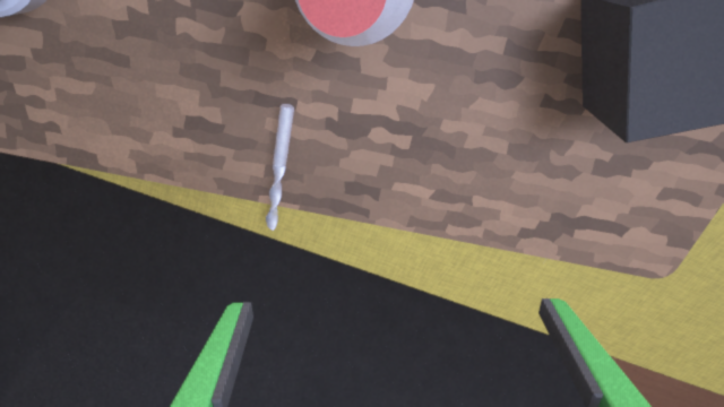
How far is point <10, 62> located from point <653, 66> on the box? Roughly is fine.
16 inches.
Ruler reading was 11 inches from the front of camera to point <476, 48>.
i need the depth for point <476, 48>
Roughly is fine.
11 inches.
